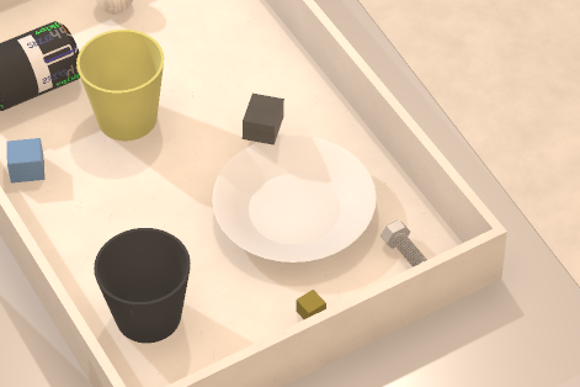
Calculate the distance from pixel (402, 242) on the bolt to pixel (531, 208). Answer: around 3.1 feet
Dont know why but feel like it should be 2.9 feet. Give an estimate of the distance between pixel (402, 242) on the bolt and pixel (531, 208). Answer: around 3.1 feet
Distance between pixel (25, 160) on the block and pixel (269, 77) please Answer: around 0.9 feet
